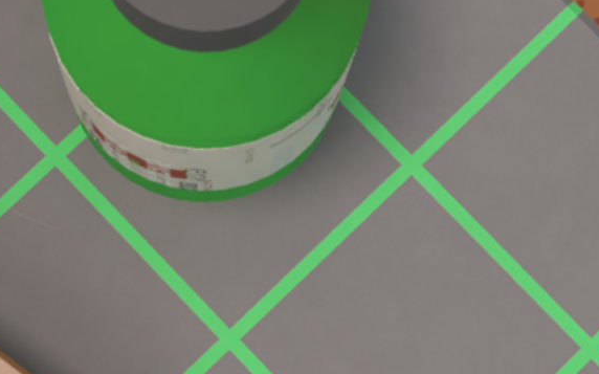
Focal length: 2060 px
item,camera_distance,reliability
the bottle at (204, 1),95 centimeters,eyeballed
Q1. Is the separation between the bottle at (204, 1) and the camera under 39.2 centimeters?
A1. yes

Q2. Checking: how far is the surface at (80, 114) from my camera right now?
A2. Maybe 33.5 centimeters.

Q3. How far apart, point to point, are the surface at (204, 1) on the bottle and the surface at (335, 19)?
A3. roughly 2.9 centimeters

